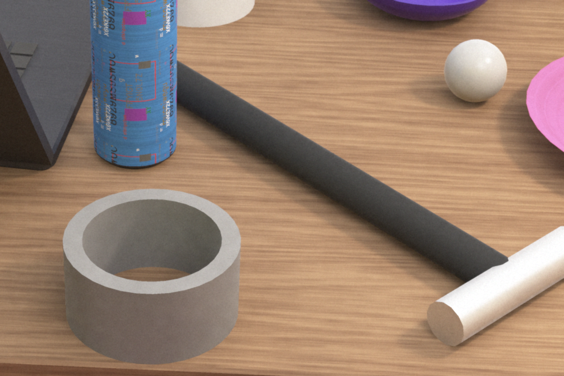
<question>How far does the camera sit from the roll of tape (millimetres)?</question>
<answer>approx. 801 millimeters</answer>
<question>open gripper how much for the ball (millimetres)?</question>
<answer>approx. 42 millimeters</answer>
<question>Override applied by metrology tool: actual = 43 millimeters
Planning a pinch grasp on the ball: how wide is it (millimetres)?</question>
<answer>43 millimeters</answer>
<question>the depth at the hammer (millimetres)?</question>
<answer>approx. 932 millimeters</answer>
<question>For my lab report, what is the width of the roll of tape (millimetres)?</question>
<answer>approx. 96 millimeters</answer>
